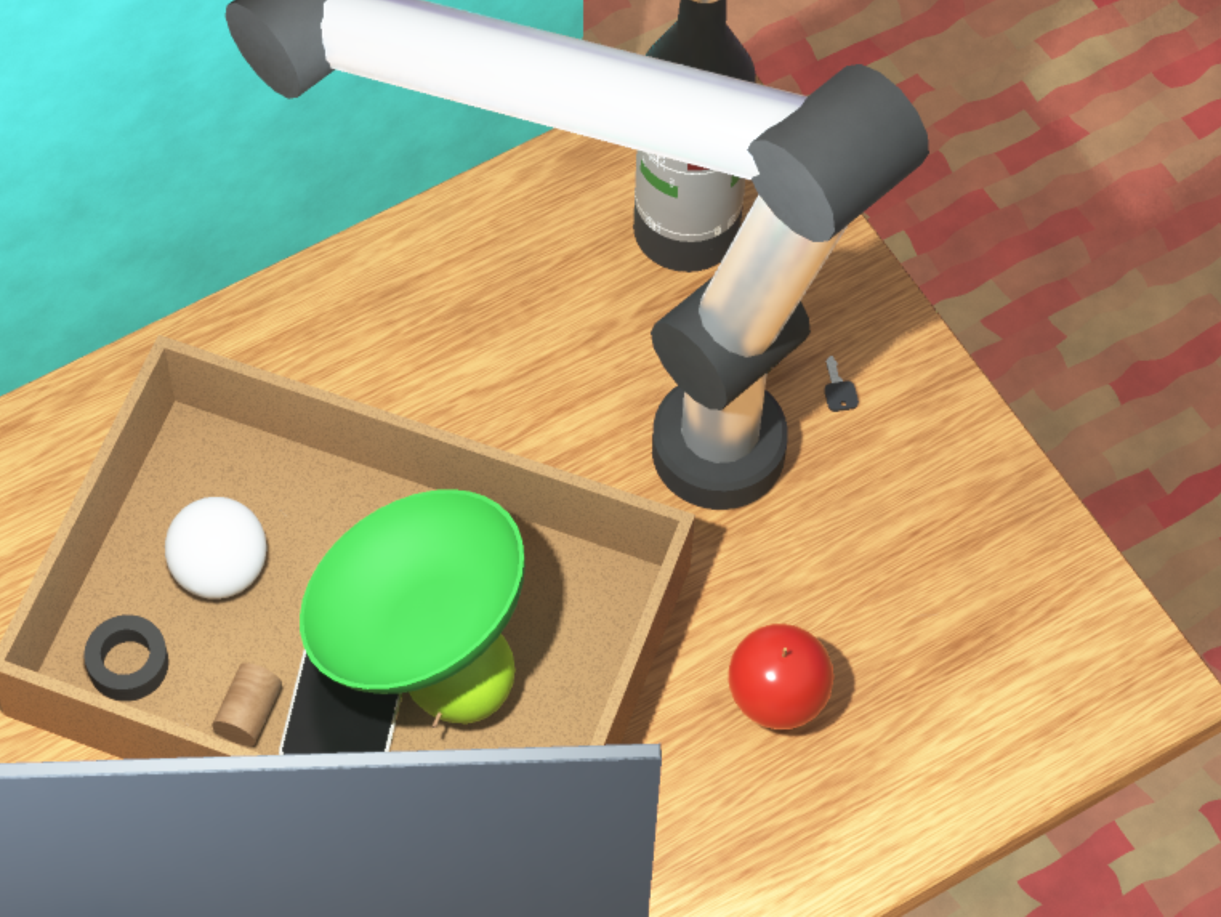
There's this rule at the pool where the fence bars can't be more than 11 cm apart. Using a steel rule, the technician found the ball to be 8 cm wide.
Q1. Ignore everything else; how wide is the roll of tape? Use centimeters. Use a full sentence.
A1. Edge to edge, the roll of tape spans 6 cm.

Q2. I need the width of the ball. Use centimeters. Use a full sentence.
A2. The width across the ball works out to 8 cm.

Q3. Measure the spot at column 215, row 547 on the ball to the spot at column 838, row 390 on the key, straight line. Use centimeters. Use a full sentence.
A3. The 3D distance between the spot at column 215, row 547 on the ball and the spot at column 838, row 390 on the key comes to 56 cm.

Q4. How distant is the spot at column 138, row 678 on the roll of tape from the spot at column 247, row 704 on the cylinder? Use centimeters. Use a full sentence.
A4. A string stretched from the spot at column 247, row 704 on the cylinder to the spot at column 138, row 678 on the roll of tape would measure 10 cm.

